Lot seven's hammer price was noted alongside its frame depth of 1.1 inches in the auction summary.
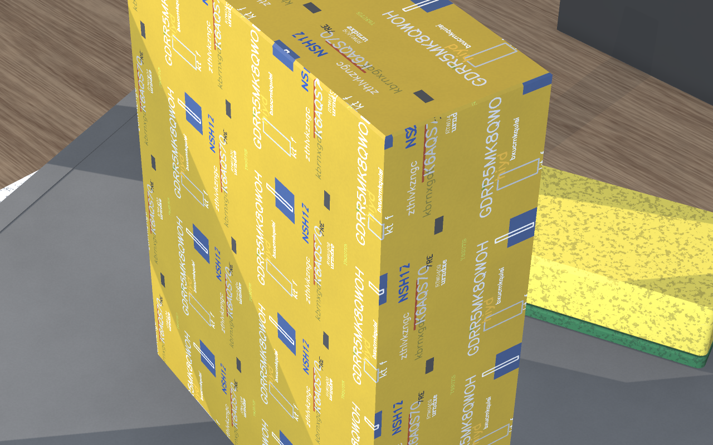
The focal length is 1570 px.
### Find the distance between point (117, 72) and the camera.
approximately 119.1 inches

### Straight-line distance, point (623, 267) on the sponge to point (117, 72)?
approximately 97.5 inches

